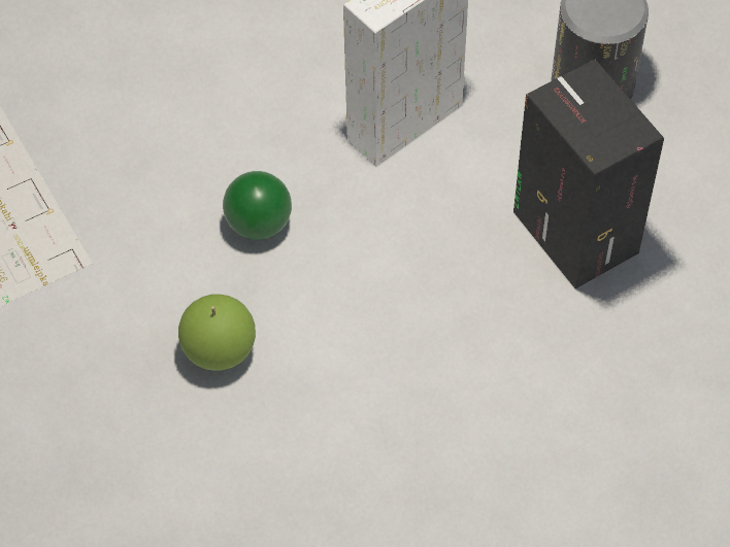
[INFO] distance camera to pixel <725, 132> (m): 1.58
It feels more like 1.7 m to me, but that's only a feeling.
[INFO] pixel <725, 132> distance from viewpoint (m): 1.58
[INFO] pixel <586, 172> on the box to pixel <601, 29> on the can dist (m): 0.19
